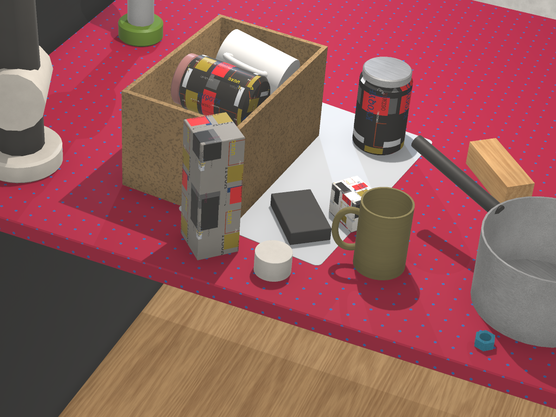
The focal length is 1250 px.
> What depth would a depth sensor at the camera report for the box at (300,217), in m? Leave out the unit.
1.88
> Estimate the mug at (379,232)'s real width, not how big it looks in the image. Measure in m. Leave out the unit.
0.11
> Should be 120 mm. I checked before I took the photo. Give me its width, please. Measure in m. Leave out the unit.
0.12
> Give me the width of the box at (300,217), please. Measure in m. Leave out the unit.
0.07
